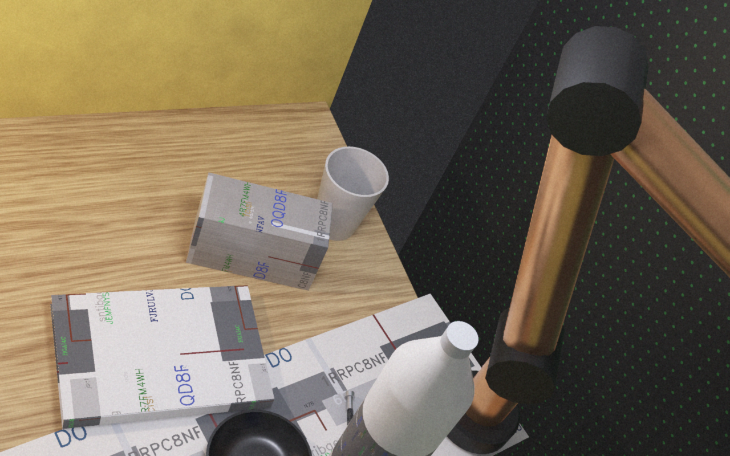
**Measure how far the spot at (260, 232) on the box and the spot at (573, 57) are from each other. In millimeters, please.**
about 481 mm

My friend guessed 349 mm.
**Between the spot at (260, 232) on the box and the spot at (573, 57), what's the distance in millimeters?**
about 481 mm

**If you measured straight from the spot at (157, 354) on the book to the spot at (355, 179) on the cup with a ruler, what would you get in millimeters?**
about 367 mm

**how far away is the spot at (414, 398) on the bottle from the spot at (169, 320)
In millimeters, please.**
about 363 mm

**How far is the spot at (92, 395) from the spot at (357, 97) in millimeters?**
about 1502 mm

